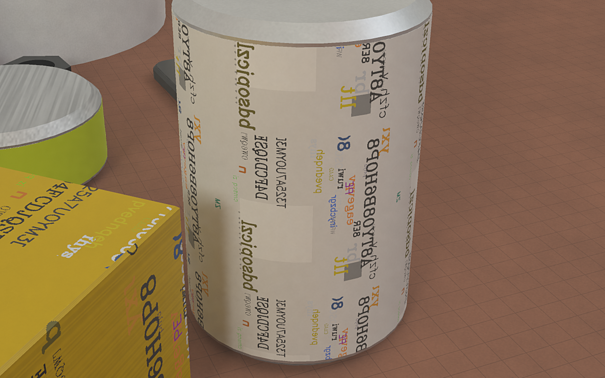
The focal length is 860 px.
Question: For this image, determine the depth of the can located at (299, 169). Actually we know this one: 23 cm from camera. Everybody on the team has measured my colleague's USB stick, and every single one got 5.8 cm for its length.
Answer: 23 cm

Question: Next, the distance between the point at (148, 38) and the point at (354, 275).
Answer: approximately 33 cm

